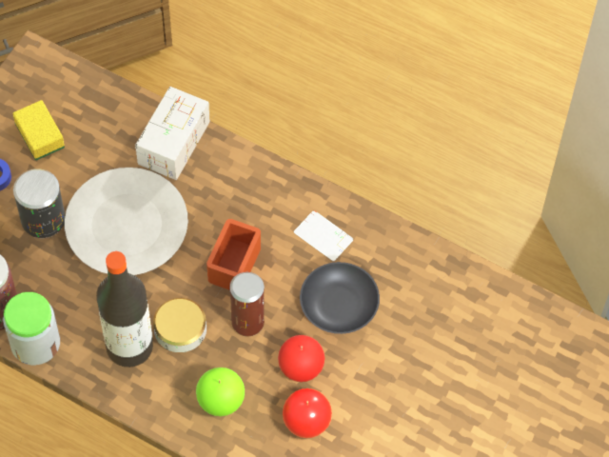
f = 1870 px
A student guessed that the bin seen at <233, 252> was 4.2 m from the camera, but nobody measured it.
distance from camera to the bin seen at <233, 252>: 3.1 m
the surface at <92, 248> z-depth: 3.1 m
